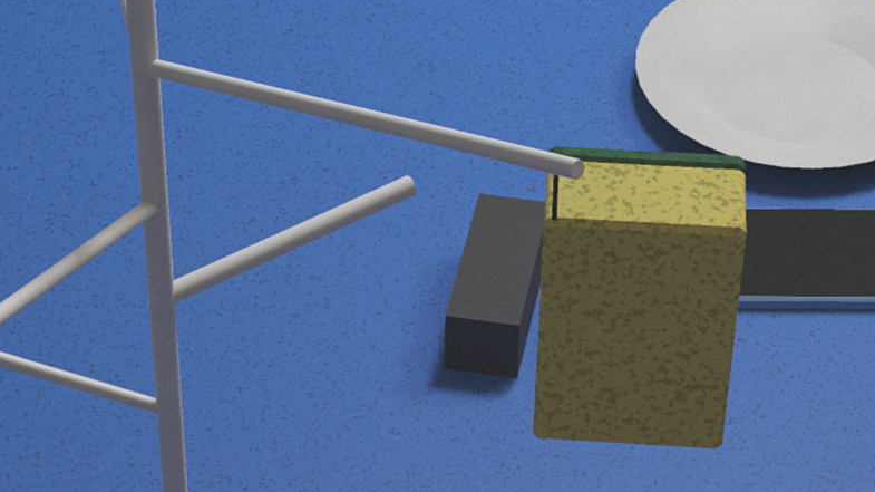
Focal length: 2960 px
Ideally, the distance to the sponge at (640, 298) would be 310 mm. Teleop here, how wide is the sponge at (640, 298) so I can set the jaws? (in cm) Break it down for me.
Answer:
Distance ≈ 91.9 cm
Opposite edges: (541, 292), (738, 302)
Apparent span = sqrt((738 - 541)^2 + (302 - 292)^2) = 197 px
Real span = distance * apparent span / focal length = 91.9 * 197 / 2960 = 6.1 cm
